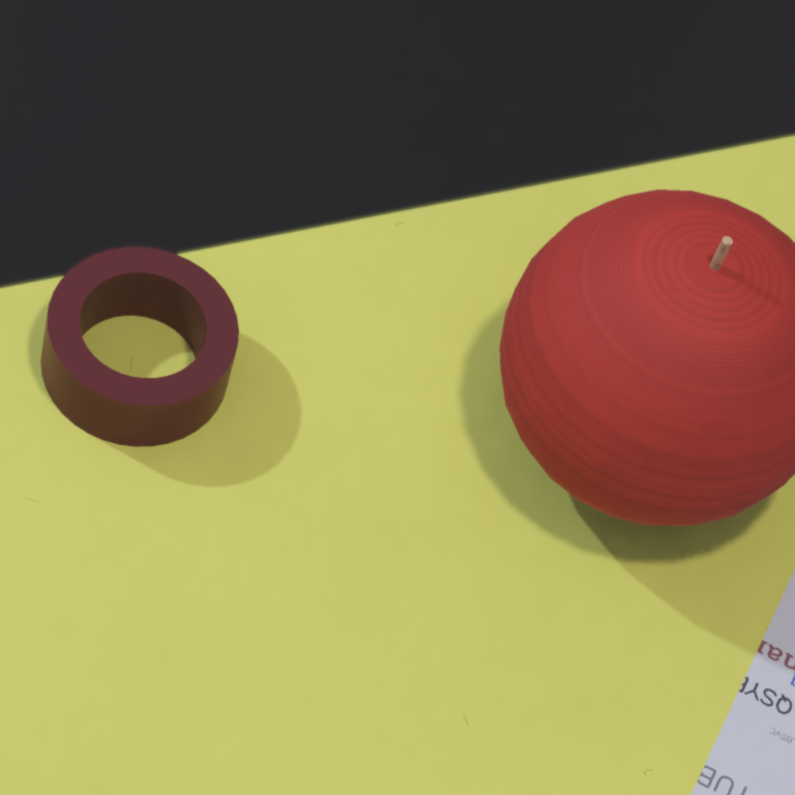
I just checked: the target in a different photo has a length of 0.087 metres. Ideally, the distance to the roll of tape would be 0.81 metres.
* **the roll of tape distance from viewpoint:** 0.67 metres
